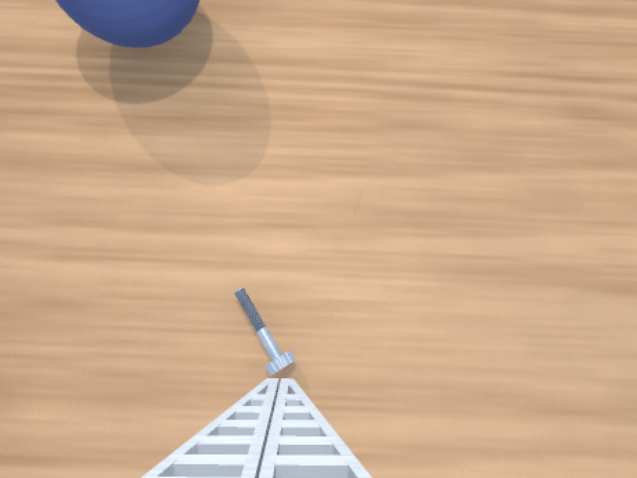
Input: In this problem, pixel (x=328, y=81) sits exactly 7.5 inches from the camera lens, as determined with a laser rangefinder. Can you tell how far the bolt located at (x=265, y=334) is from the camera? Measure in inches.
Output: Approximately 5.9 inches
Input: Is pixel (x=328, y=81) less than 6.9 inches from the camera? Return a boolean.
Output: False
